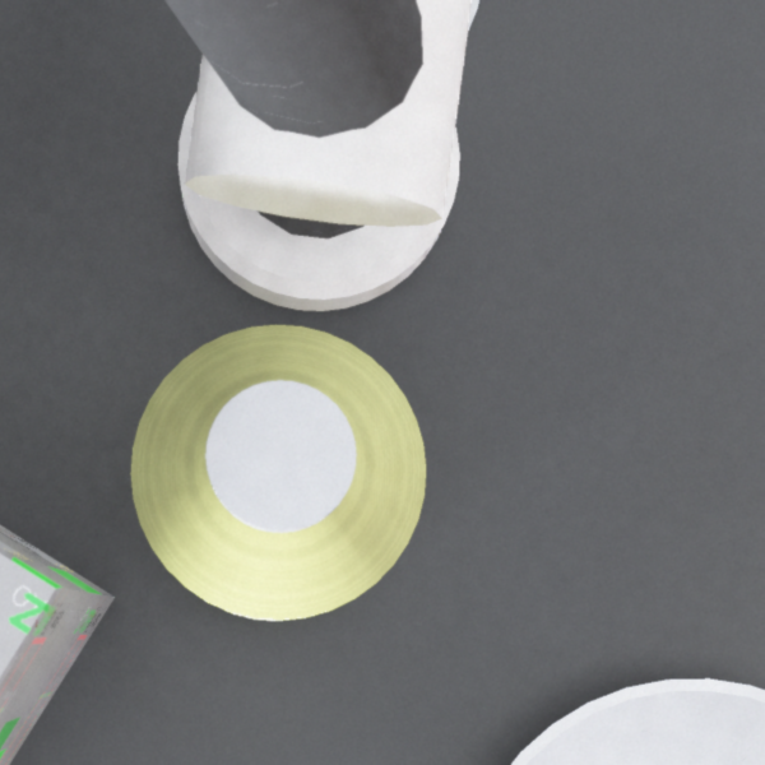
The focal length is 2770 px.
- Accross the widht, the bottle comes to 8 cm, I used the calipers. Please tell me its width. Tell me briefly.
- The true width of the bottle is 8 cm.
